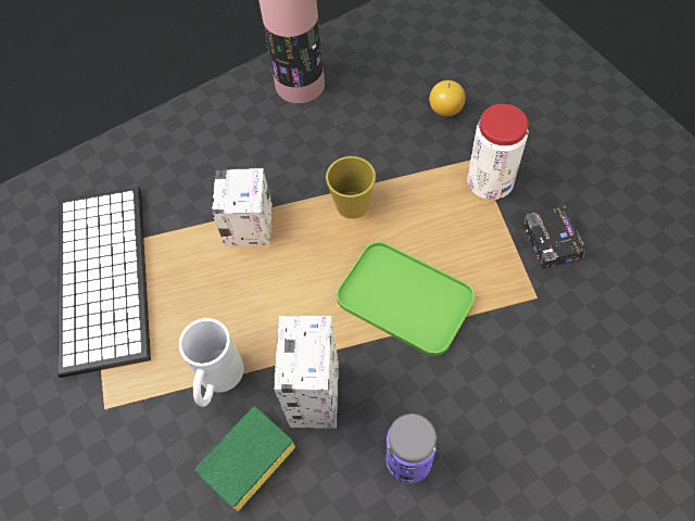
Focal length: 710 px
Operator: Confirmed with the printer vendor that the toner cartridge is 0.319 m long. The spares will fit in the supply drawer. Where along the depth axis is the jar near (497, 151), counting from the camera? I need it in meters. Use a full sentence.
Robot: Along the camera's viewing axis, the jar near (497, 151) is 1.013 m out.
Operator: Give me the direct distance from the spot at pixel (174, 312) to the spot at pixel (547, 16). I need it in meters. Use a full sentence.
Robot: In the real scene, the spot at pixel (174, 312) and the spot at pixel (547, 16) are separated by 0.862 m, point to point.
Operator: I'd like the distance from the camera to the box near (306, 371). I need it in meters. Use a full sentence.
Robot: The box near (306, 371) is at a depth of 0.83 m.
